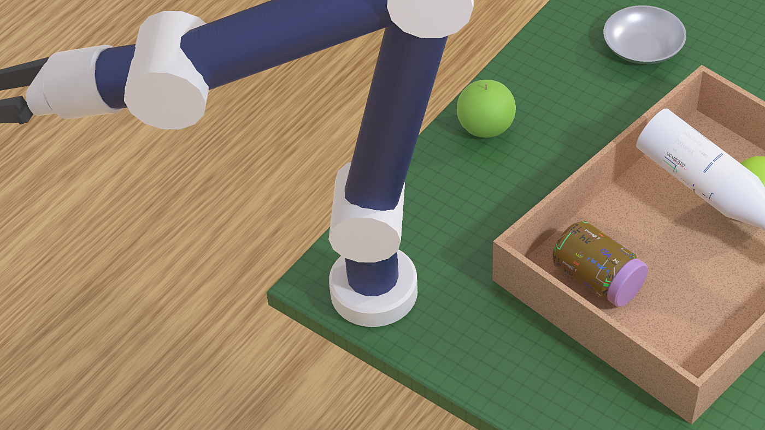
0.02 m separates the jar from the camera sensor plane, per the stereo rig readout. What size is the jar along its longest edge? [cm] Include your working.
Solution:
0.02 m can't be right, so I'll go by the picture.
Depth ≈ 177.5 cm
Edges: (560, 237), (639, 290)
Size in pixels = √((639 - 560)² + (290 - 237)²) = 95 px
Focal length ≈ 1500 px
Actual size = depth × size in pixels / focal length = 177.5 × 95 / 1500 = 11.2 cm
